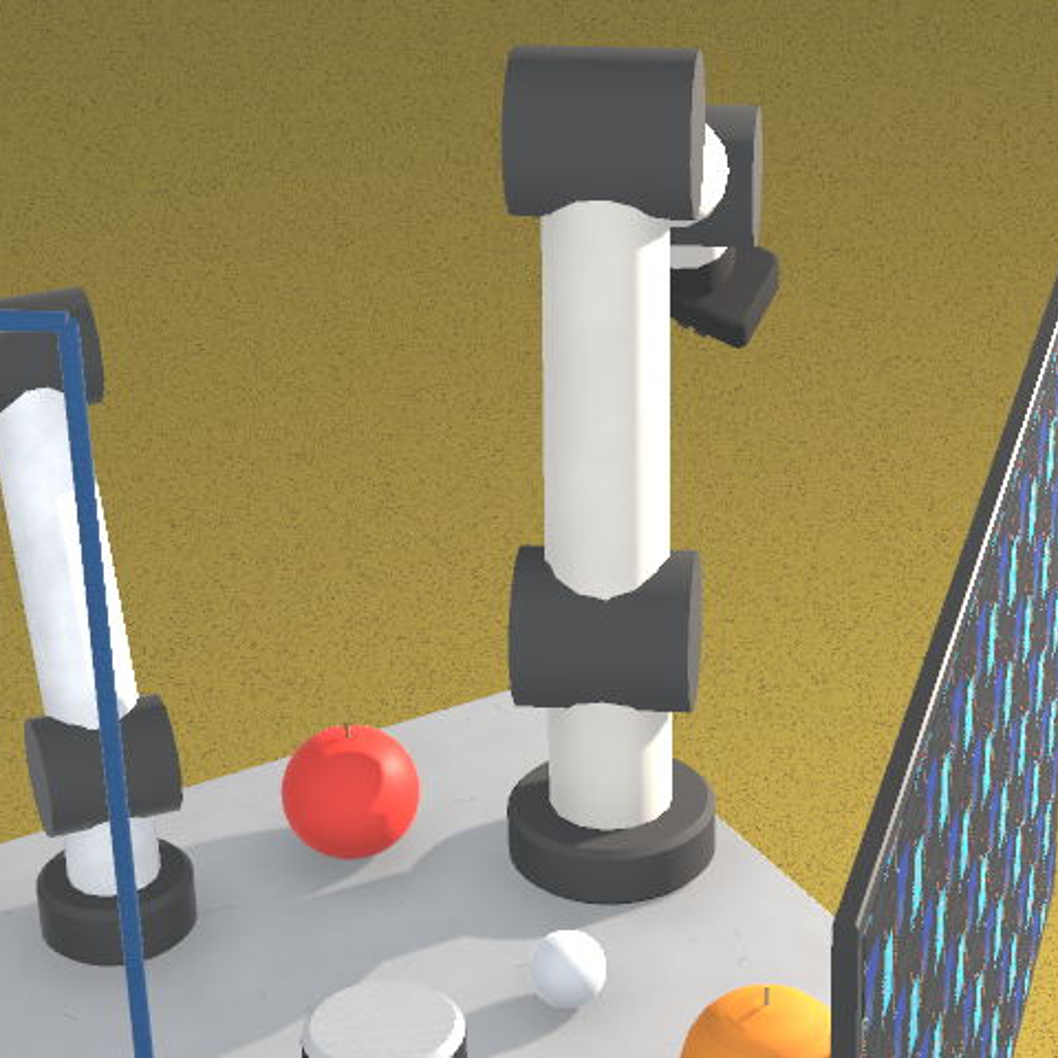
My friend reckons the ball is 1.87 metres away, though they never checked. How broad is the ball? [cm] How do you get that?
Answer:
Distance: about 165.5 cm
Edge pixels: (530, 969), (605, 969)
Apparent size = 605 - 530 = 75 px
Focal length: about 3270 px
True size = distance * apparent size / focal length = 165.5 * 75 / 3270 = 3.8 cm
